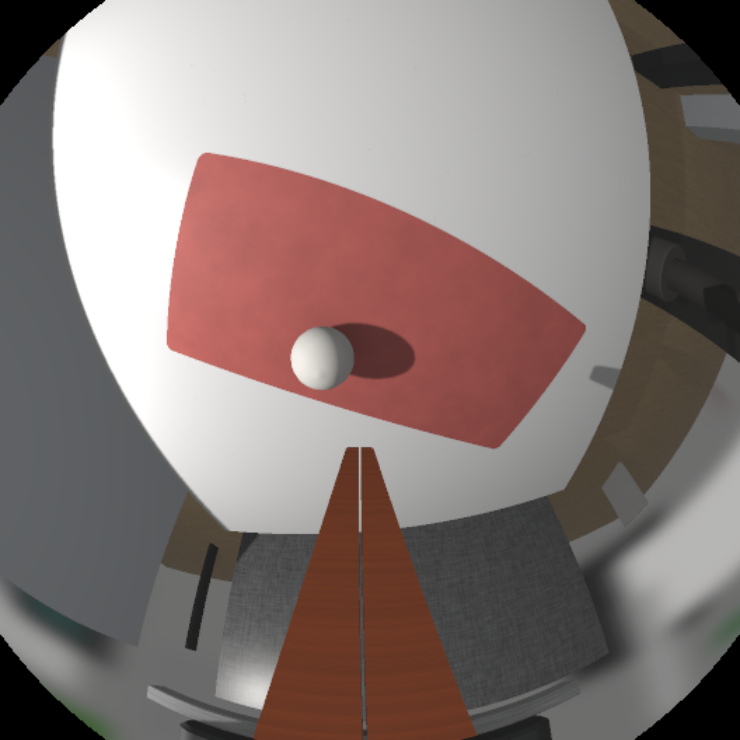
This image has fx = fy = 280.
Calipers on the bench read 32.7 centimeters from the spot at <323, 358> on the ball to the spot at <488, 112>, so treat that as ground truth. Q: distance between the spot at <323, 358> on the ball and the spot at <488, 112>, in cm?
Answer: 32.7 centimeters
